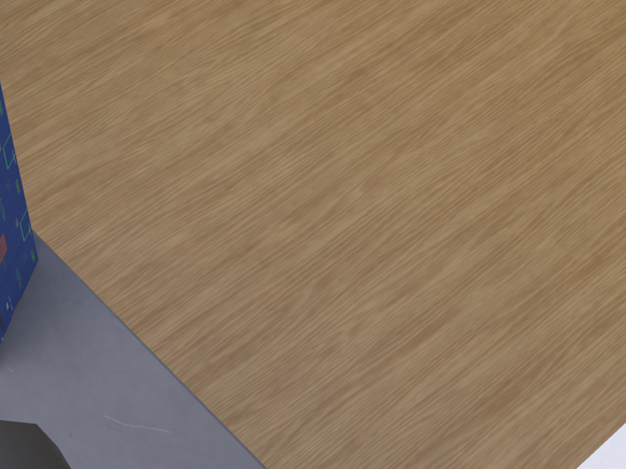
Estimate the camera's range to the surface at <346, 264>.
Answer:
The depth is 179cm.
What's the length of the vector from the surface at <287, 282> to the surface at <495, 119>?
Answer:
Roughly 43cm.
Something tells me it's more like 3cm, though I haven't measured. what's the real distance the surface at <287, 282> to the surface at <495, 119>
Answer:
I get 43cm.
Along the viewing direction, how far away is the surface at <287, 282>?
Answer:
About 177cm from the camera.
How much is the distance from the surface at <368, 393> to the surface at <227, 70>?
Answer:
roughly 58cm
